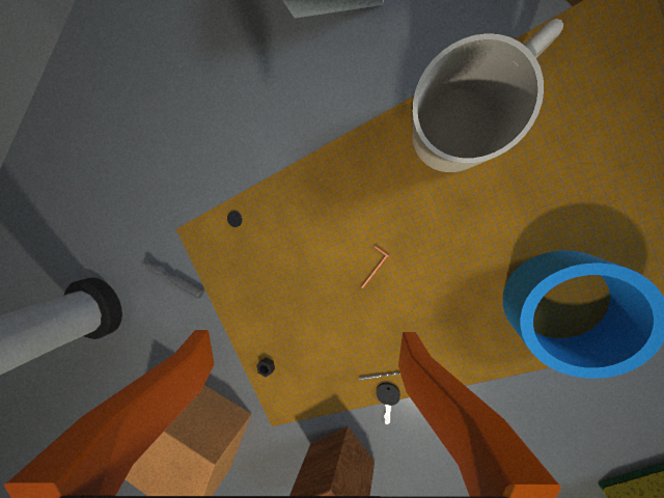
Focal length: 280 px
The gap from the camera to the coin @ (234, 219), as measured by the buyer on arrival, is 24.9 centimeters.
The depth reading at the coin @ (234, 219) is 24.9 centimeters.
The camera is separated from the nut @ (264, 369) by 27 centimeters.
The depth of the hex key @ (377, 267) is 22.2 centimeters.
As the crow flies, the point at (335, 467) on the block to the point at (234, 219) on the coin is 21.7 centimeters.
